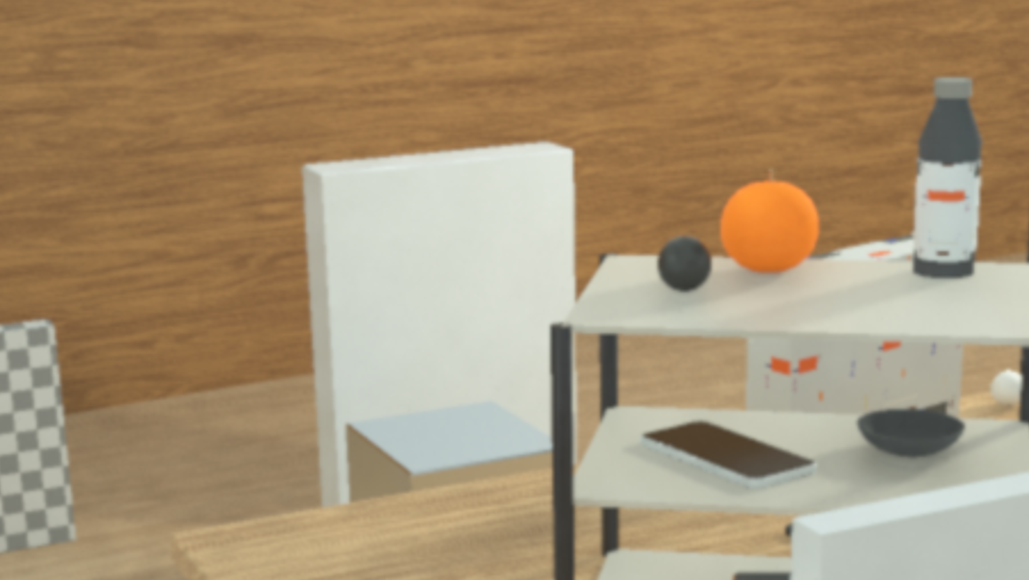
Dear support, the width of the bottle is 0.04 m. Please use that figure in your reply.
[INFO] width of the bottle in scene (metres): 0.04
